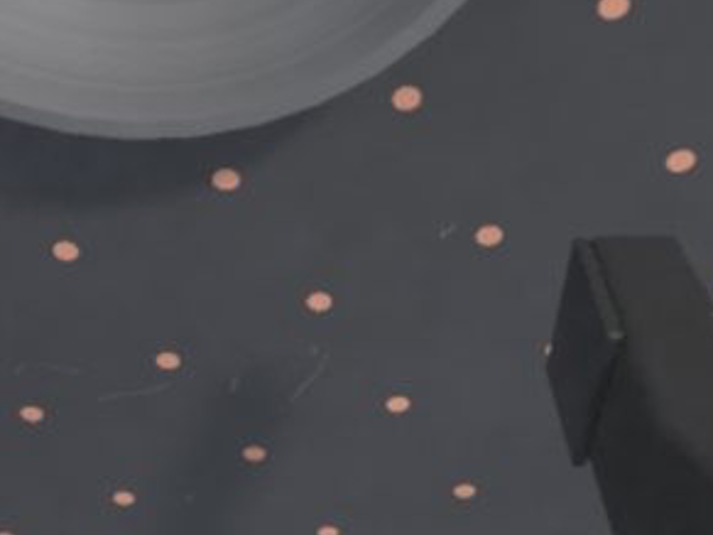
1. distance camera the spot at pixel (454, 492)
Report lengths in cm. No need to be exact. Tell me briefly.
26 centimetres or so.
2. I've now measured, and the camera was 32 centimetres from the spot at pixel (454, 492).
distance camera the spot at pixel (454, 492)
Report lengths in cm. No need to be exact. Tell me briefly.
The depth is 32 centimetres.
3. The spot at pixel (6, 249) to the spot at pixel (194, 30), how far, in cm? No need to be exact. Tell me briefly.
8 centimetres
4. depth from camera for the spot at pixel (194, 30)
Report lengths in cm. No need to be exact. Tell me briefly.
19 centimetres.
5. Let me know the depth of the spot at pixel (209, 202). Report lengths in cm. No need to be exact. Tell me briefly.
24 centimetres from the camera.
